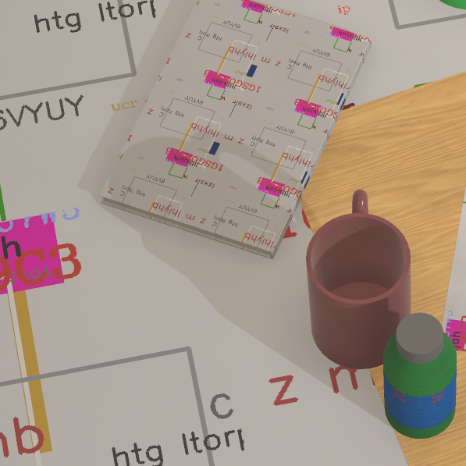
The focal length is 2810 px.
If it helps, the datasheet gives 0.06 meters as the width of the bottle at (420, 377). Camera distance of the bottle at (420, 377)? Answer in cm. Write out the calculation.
Actual span = 6.0 cm (your figure)
Endpoints: (383, 375), (456, 375)
Span in the image = 456 - 383 = 73 px
Depth = focal length * actual span / span in the image = 2810 * 6.0 / 73 = 231.0 cm
